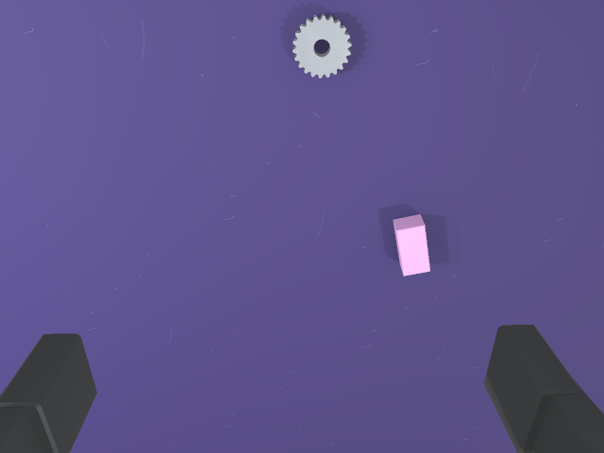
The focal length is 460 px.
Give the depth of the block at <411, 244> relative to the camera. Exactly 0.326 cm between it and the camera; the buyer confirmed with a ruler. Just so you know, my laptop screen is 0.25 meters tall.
About 0.326 meters, going by the photo. Is 0.326 cm a typo?

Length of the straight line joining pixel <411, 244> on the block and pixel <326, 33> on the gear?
0.153 meters

